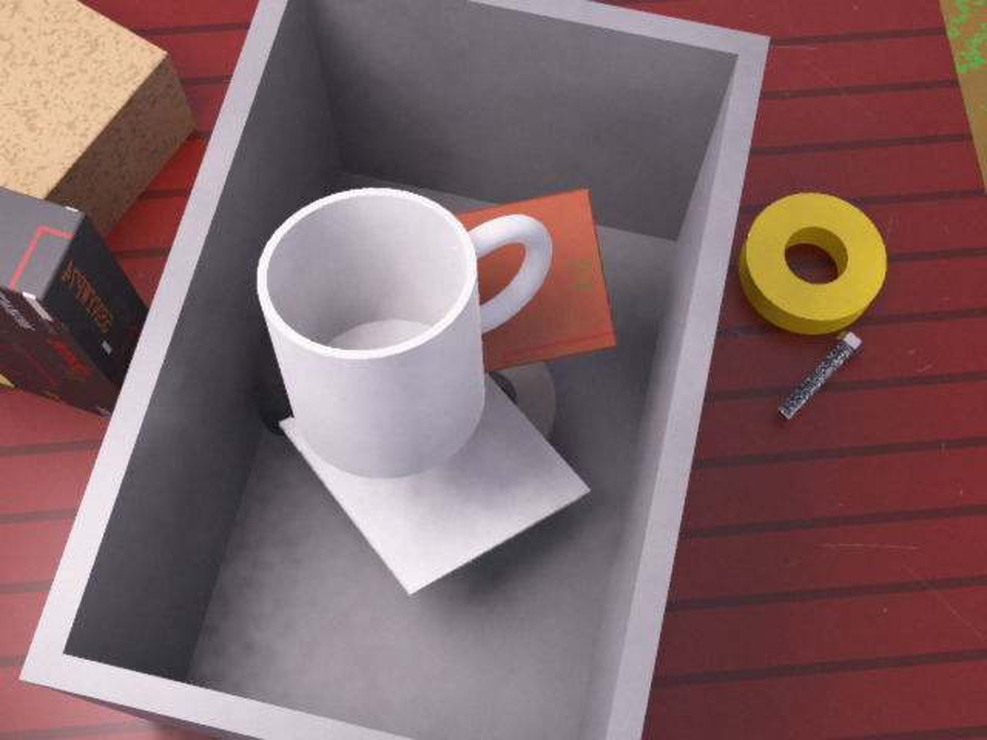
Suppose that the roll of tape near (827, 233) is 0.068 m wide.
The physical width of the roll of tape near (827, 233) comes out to 0.068 m.
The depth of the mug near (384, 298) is 0.489 m.
